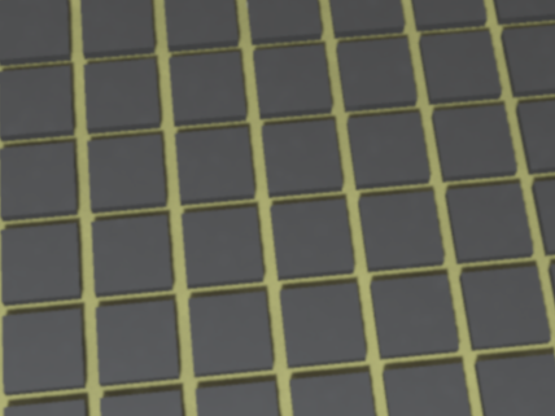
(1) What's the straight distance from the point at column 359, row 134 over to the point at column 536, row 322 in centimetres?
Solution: It's about 5.5 centimeters.
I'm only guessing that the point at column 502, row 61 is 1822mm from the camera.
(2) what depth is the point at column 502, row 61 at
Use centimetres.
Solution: It's 27.2 centimeters away.
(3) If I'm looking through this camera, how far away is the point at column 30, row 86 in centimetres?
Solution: Roughly 26.4 centimeters from the viewpoint.
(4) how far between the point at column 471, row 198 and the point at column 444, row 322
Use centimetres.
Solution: approx 2.8 centimeters
